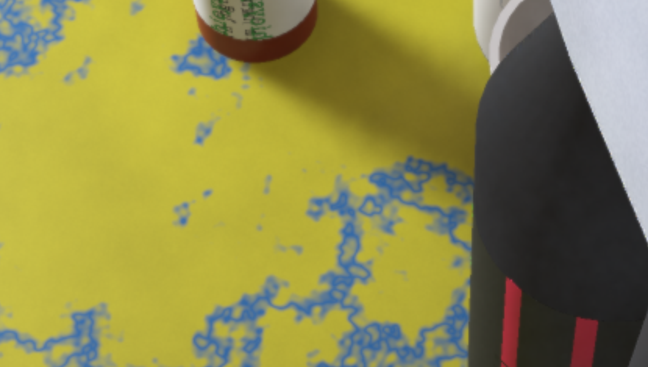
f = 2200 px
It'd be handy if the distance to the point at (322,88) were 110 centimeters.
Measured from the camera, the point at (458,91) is 80.4 centimeters away.
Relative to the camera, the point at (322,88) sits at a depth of 80.8 centimeters.
